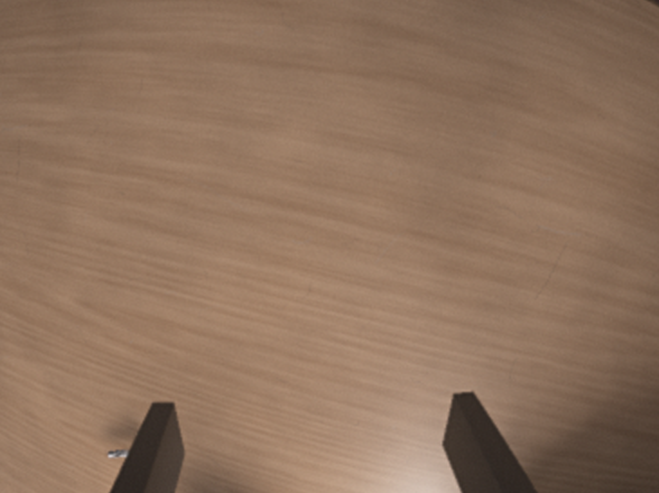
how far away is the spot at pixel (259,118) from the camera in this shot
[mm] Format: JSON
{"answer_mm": 125}

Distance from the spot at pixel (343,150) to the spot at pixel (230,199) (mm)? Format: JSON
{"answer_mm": 39}

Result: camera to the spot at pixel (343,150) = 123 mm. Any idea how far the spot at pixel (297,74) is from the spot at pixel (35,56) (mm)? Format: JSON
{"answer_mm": 98}

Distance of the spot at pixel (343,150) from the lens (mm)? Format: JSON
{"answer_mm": 123}

